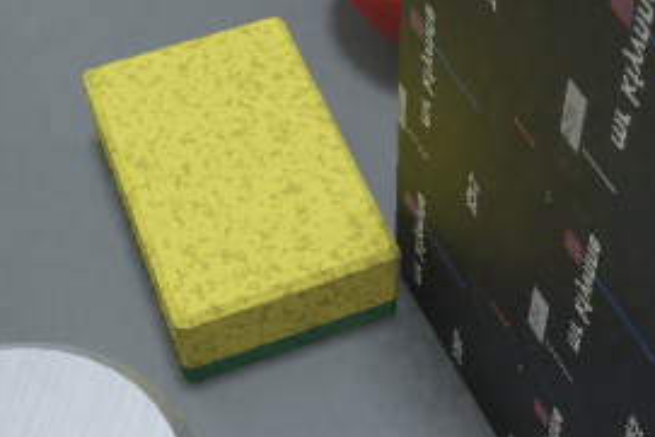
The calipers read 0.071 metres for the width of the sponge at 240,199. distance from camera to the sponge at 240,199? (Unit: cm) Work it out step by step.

Physical span = 7.1 cm (your figure)
Endpoints: (134, 231), (349, 153)
Apparent span = √((349 - 134)² + (231 - 153)²) = 229 px
Focal length ≈ 1410 px
Distance from the camera = focal length × physical span / apparent span = 1410 × 7.1 / 229 = 43.7 cm
